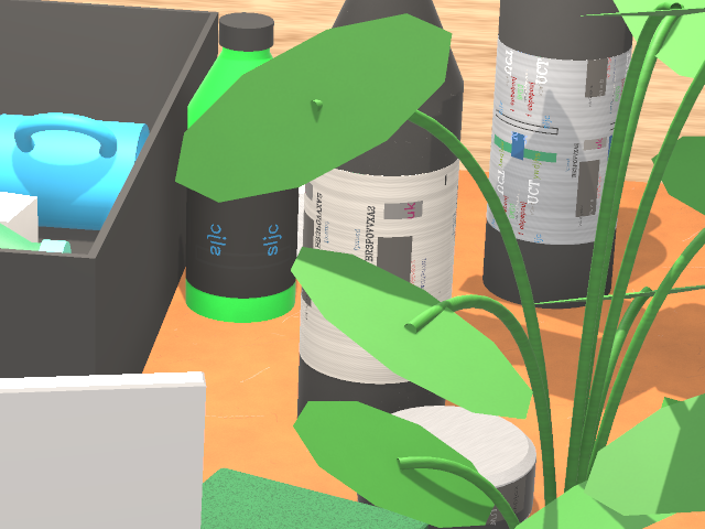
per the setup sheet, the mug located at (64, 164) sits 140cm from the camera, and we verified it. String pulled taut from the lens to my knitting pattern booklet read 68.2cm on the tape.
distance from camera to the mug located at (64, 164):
140cm
